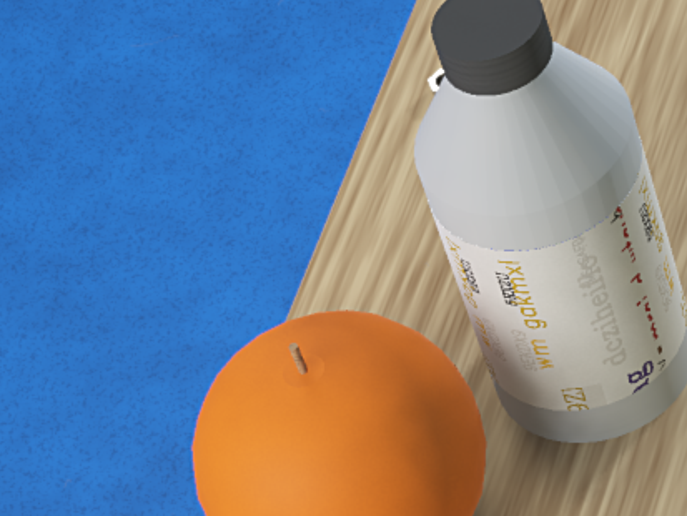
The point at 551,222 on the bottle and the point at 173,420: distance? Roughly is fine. 102 cm
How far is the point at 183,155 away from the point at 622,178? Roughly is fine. 115 cm
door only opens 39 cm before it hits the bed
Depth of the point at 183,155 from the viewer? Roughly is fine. 198 cm
